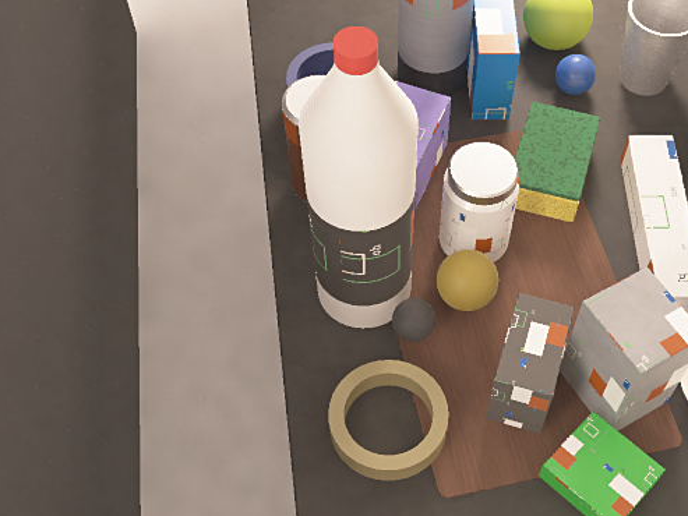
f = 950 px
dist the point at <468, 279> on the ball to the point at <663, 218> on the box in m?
A string stretched from the point at <468, 279> on the ball to the point at <663, 218> on the box would measure 0.208 meters.
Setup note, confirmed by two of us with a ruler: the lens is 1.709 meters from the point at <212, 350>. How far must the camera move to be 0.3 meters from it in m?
Going by the figure you gave, it's 1.409 meters.
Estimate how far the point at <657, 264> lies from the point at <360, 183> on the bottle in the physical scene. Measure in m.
As the crow flies, the point at <360, 183> on the bottle to the point at <657, 264> is 0.355 meters.
